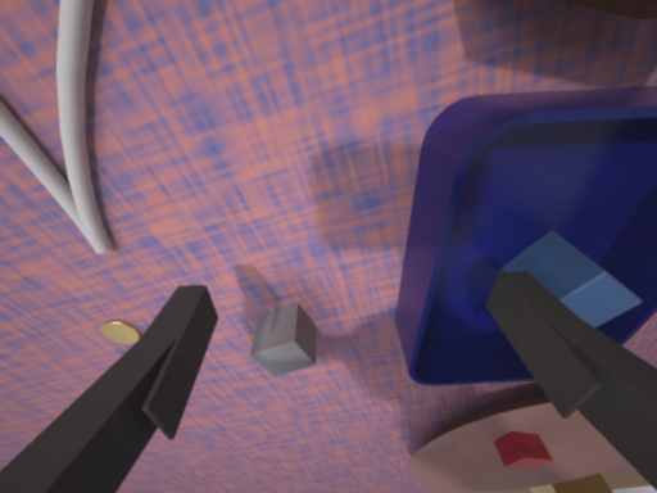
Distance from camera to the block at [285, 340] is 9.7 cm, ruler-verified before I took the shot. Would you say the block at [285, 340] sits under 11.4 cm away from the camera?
yes
